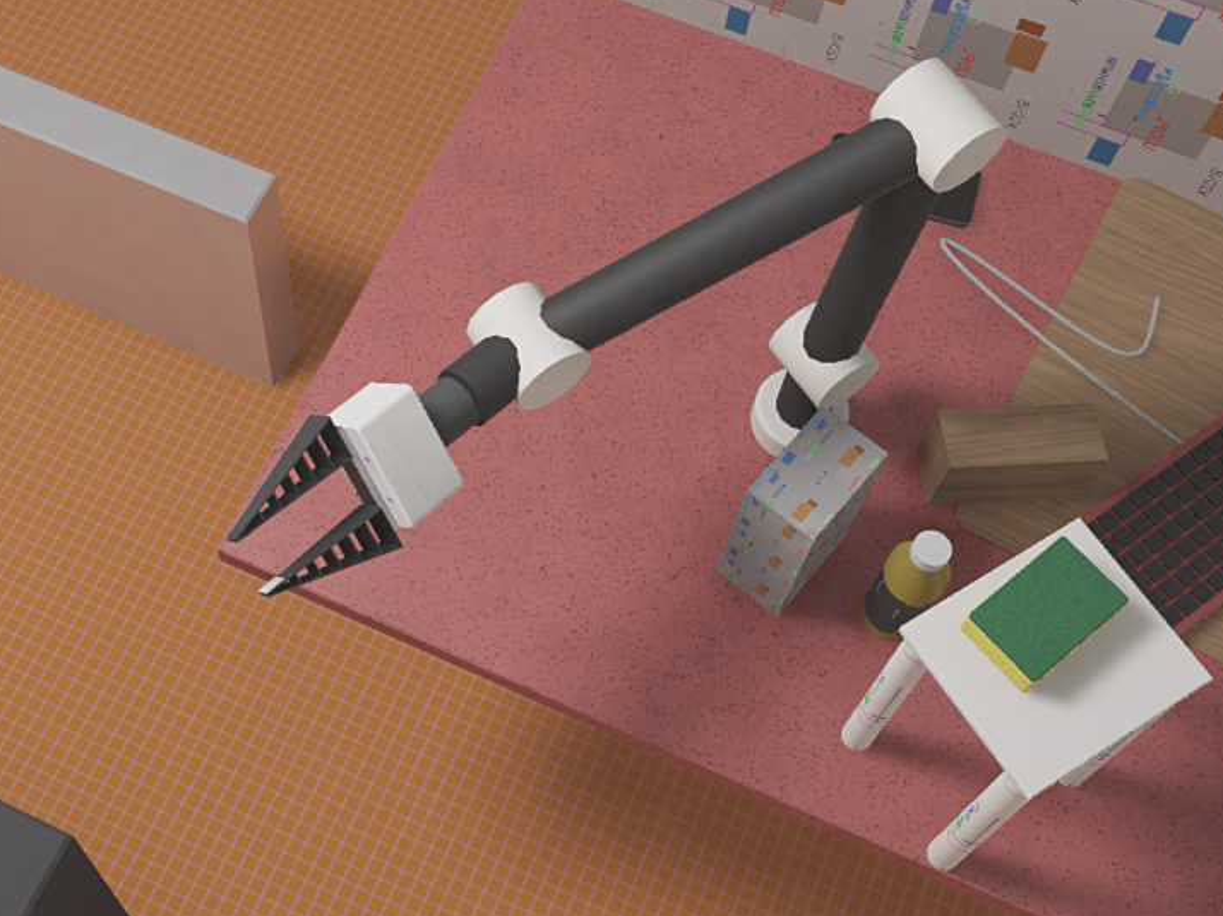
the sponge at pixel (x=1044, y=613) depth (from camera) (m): 1.28
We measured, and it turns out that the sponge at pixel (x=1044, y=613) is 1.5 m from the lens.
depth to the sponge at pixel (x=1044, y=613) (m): 1.5
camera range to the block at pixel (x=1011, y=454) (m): 1.83
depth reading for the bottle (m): 1.73
